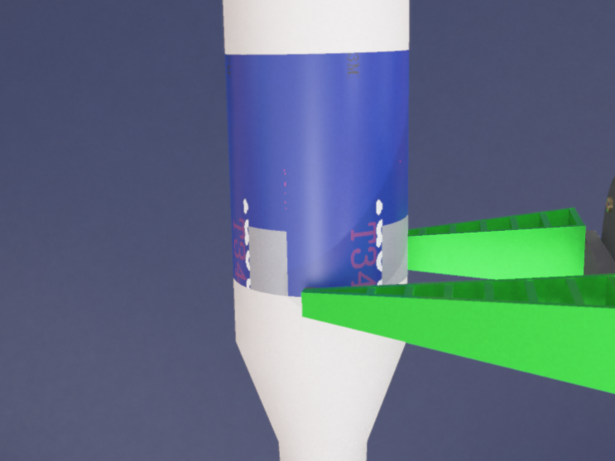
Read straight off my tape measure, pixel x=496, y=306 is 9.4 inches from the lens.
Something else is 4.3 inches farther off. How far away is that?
Going by the figure you gave, it's 13.7 inches.

